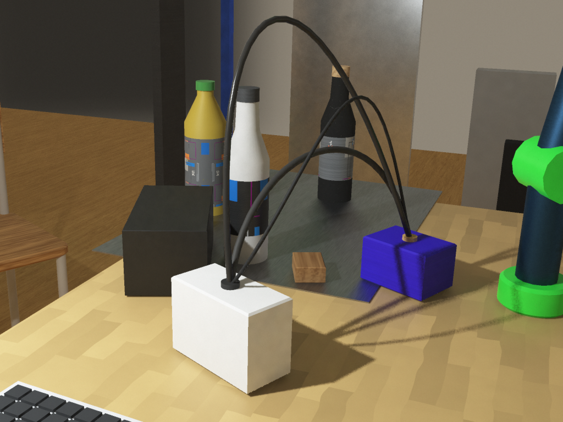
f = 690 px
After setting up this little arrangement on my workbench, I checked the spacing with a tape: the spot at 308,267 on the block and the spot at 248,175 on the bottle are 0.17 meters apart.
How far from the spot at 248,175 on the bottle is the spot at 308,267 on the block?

0.17 meters

